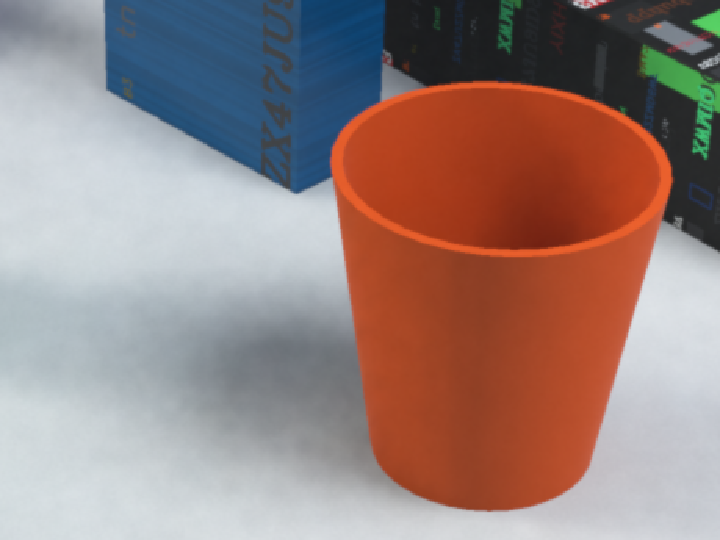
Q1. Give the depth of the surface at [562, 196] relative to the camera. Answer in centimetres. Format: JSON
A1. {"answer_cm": 69.1}

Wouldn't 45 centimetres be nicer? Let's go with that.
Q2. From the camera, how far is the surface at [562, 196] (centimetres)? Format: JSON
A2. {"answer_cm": 69.1}

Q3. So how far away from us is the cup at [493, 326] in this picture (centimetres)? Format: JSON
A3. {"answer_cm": 63}

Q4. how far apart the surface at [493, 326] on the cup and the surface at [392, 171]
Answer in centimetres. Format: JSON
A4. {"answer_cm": 7.1}

